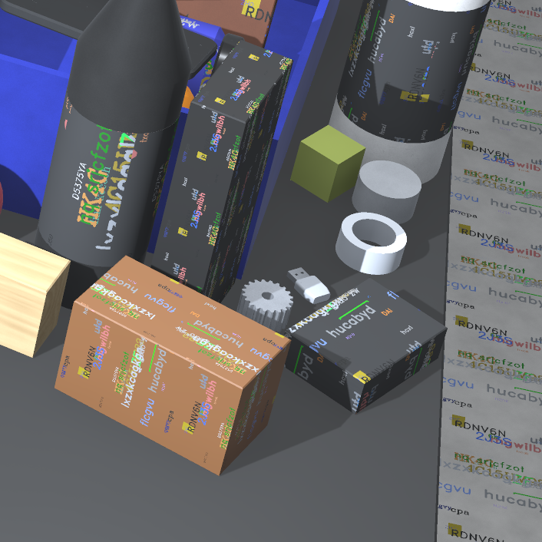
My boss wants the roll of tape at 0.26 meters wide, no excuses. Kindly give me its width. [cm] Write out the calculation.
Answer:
Distance: about 215.3 cm
Edge pixels: (339, 234), (402, 253)
Apparent size = sqrt((402 - 339)^2 + (253 - 234)^2) = 66 px
Focal length: about 3070 px
Real size = distance * apparent size / focal length = 215.3 * 66 / 3070 = 4.6 cm
